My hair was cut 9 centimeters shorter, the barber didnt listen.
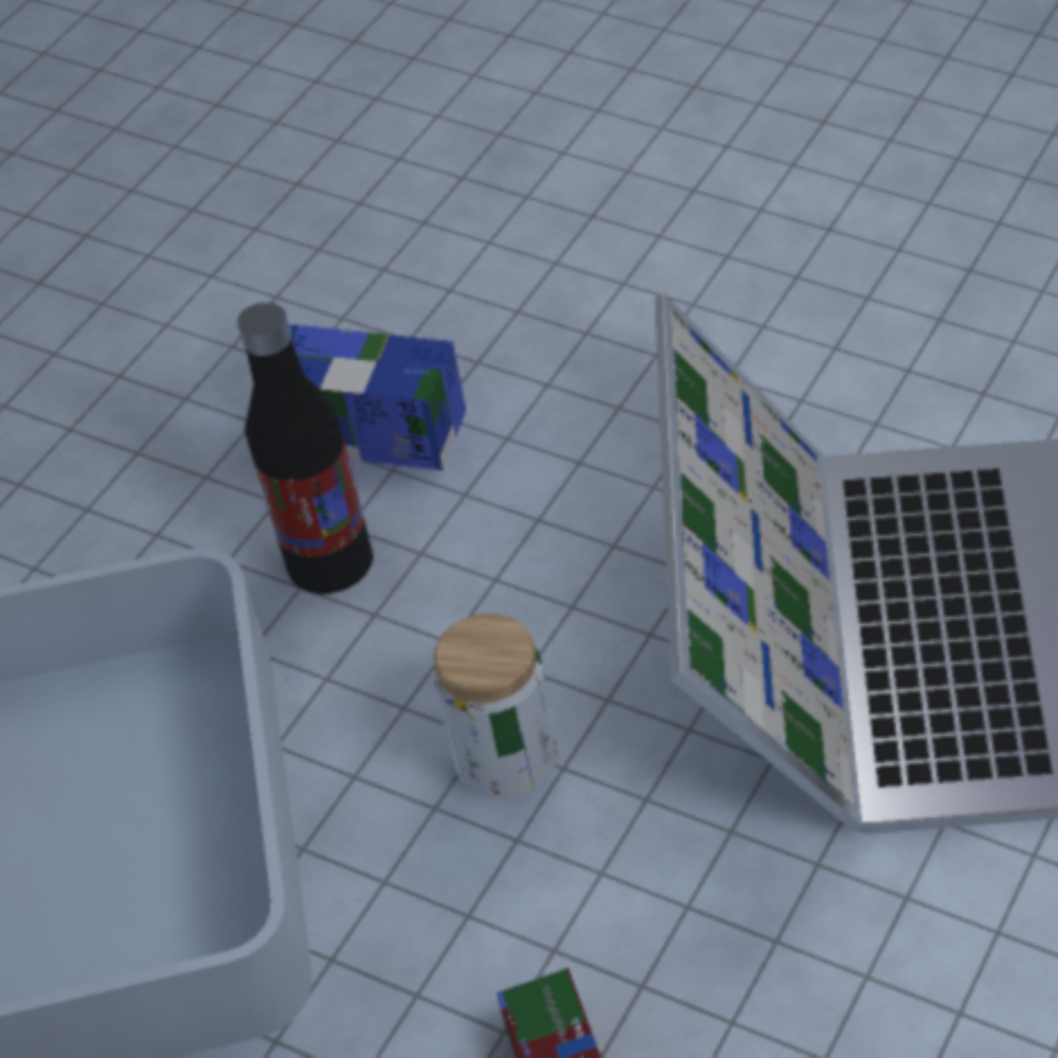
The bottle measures 6 centimeters across.
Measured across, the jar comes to 6 centimeters.
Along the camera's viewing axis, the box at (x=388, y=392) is 161 centimeters out.
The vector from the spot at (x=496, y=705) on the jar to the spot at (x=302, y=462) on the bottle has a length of 22 centimeters.
